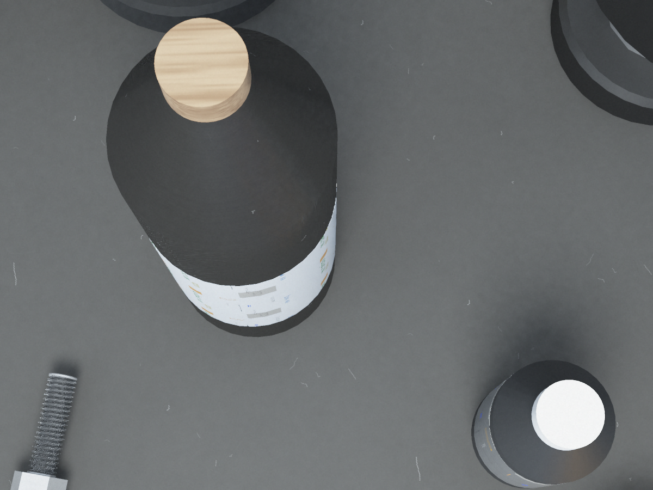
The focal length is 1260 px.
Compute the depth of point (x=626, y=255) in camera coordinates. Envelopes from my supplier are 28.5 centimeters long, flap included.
70.5 centimeters
